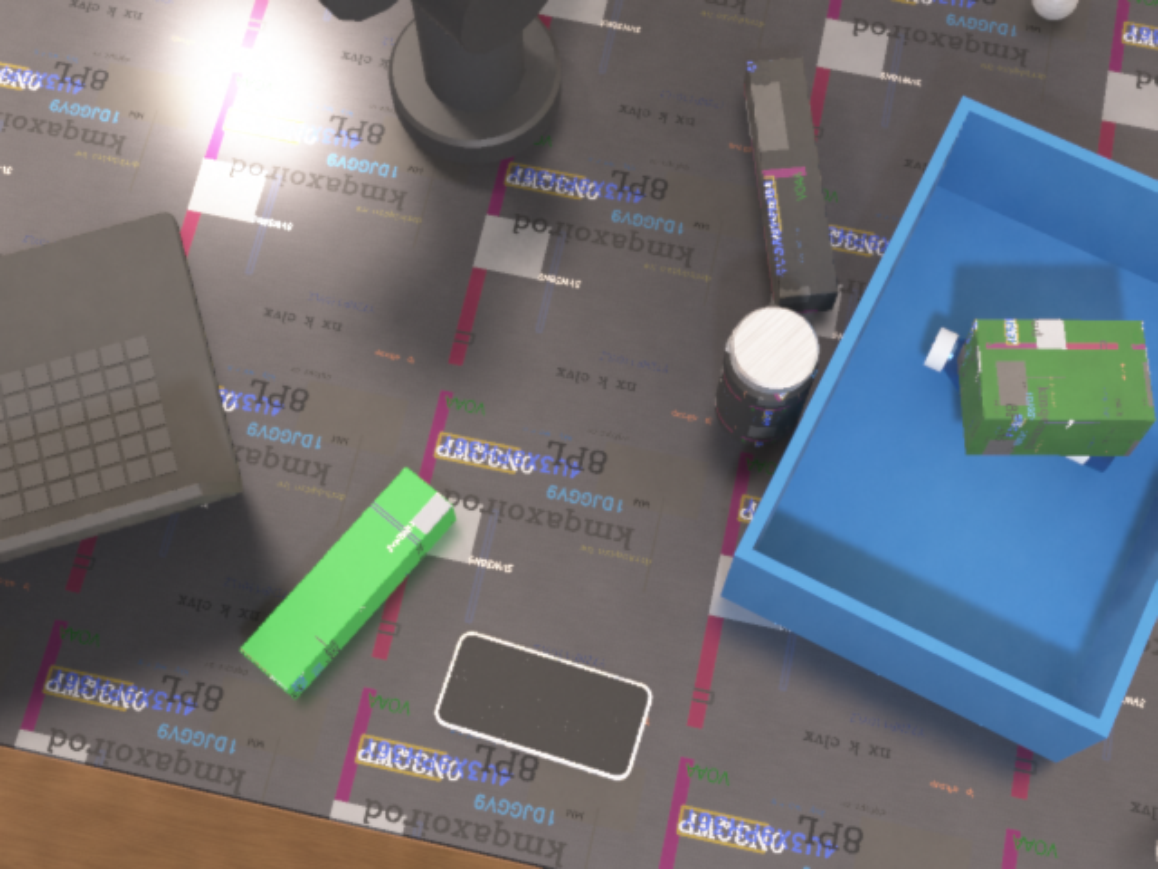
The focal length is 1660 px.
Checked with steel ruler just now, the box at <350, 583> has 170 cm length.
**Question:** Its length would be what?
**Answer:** Roughly 173 mm. The 170 cm figure must have the wrong number or unit.

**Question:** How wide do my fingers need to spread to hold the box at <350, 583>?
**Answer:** Something like 51 mm.

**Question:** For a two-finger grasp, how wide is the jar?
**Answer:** roughly 61 mm

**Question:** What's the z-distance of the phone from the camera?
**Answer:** Looks like 1167 mm.

